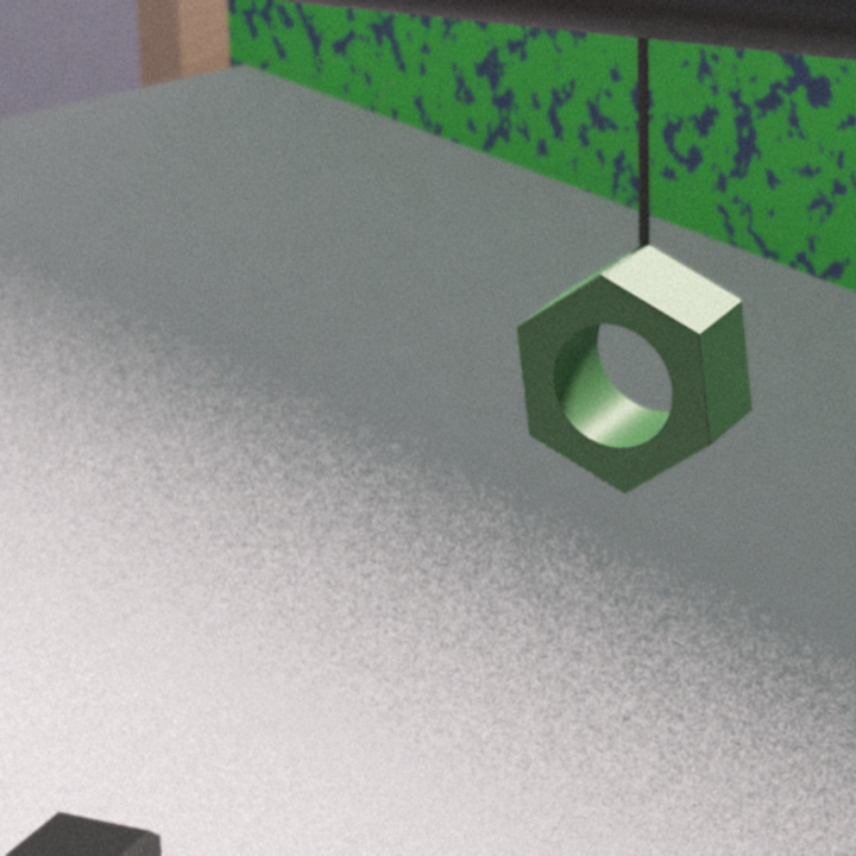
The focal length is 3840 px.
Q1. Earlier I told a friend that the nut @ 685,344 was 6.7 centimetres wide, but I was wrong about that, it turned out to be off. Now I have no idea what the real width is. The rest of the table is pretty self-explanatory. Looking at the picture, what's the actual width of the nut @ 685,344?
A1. That'd be about 4.8 centimetres.

